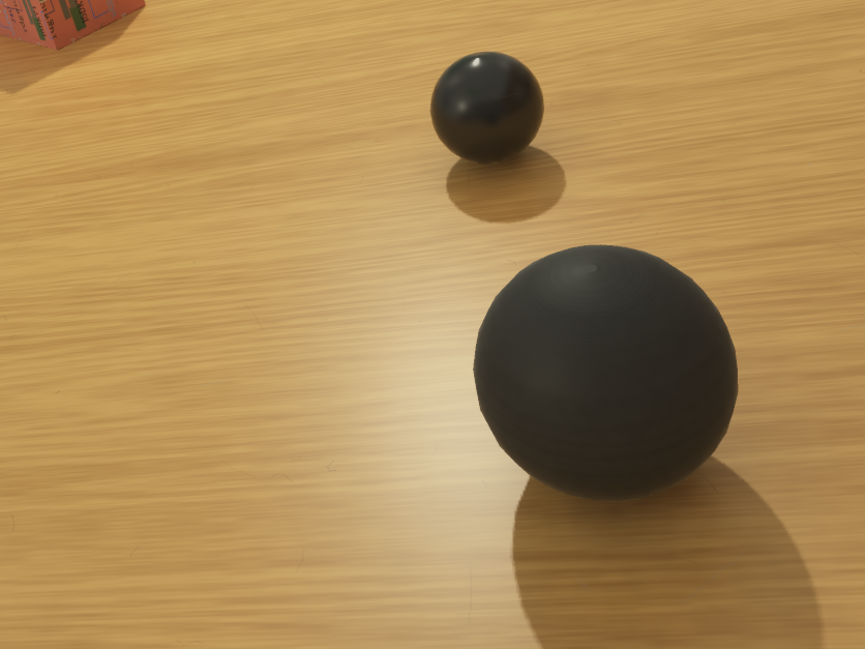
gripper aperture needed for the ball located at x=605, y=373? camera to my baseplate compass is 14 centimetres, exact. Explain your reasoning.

Distance ≈ 22.8 cm
Endpoints: (512, 279), (700, 467)
Size in pixels = √((700 - 512)² + (467 - 279)²) = 266 px
Focal length ≈ 1070 px
True size = distance · size in pixels / focal length = 22.8 · 266 / 1070 = 5.7 cm
